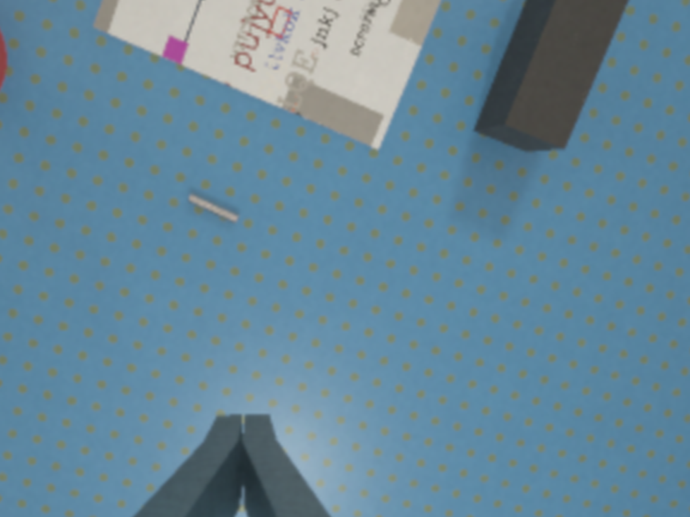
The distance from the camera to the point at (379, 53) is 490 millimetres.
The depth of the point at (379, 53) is 490 millimetres.
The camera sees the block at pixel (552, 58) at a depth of 446 millimetres.
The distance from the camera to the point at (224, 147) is 483 millimetres.
